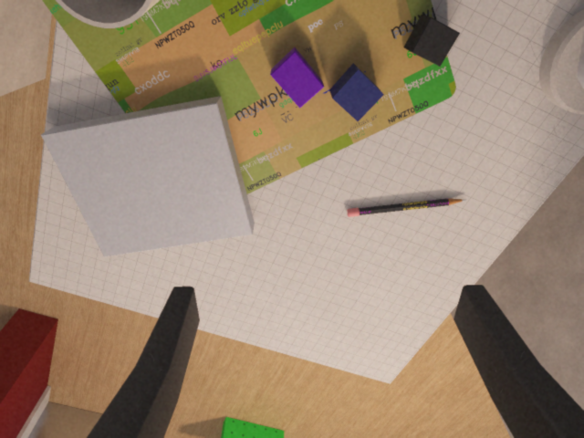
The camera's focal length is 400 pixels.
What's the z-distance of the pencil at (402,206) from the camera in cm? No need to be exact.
42
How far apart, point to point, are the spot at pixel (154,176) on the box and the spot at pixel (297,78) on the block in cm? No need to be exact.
16
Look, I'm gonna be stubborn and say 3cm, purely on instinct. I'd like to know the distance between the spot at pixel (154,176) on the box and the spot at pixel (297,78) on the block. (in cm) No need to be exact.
16
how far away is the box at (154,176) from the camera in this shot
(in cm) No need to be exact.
38
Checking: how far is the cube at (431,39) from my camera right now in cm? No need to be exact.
32
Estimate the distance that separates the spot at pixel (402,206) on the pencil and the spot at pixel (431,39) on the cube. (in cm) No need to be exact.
17
